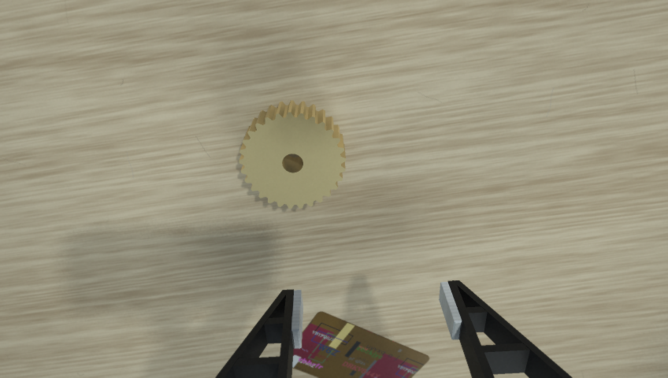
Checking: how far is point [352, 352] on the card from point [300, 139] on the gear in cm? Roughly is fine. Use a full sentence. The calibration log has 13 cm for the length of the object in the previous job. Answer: From point [352, 352] on the card to point [300, 139] on the gear it is 16 cm.
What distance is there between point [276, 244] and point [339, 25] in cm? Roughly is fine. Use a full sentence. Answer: Measured in 3D, the distance from point [276, 244] to point [339, 25] is 12 cm.
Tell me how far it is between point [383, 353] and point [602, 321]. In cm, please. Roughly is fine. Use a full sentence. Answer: The straight-line distance between point [383, 353] and point [602, 321] is 14 cm.
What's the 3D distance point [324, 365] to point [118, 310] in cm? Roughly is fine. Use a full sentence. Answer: Between point [324, 365] and point [118, 310], the distance is 14 cm.
